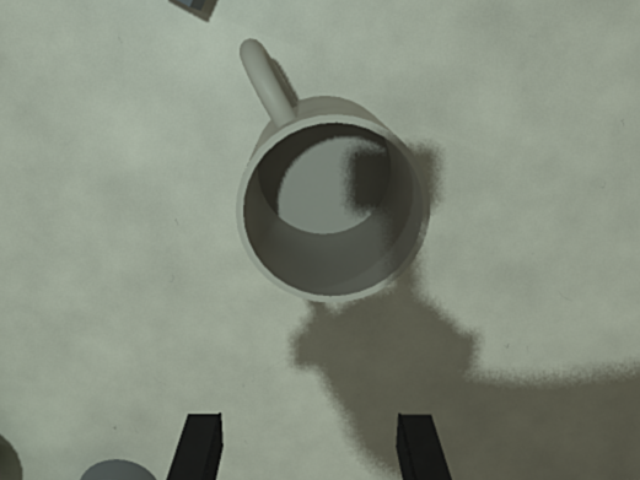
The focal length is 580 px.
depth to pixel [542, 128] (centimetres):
31.7
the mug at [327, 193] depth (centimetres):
32
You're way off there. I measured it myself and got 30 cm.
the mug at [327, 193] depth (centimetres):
30
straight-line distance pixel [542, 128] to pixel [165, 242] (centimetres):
20.6
